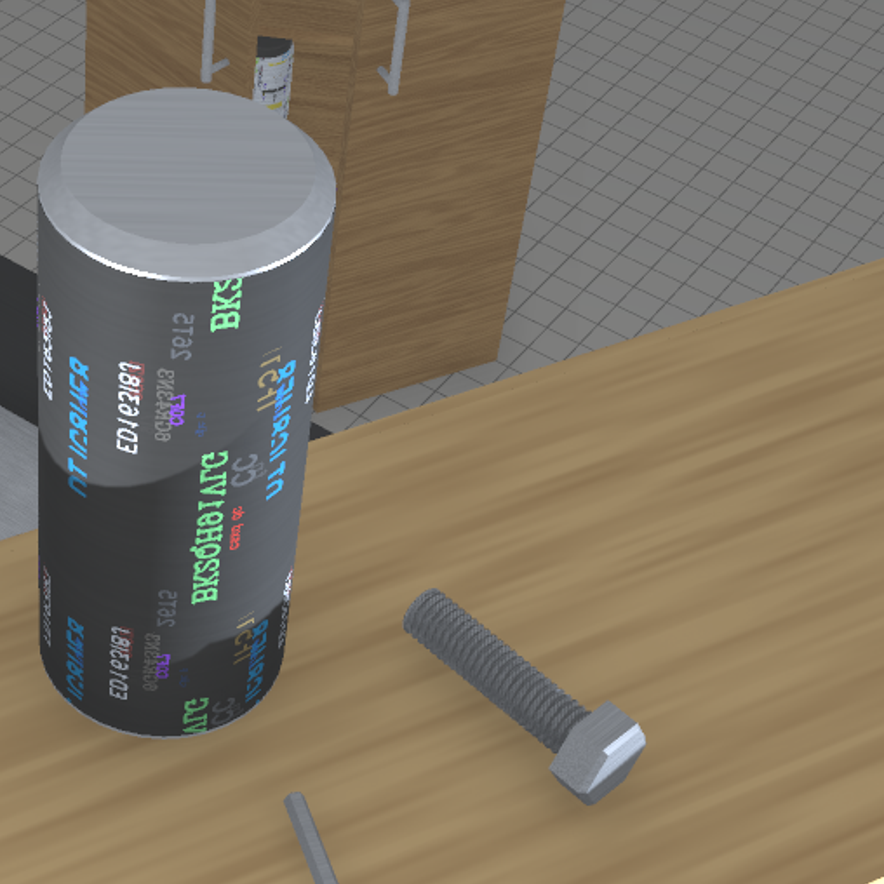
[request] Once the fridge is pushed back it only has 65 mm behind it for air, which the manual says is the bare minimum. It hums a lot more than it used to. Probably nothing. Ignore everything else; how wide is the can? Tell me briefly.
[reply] Just about 51 mm.
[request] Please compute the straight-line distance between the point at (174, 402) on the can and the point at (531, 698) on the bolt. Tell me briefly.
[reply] About 118 mm, straight-line.
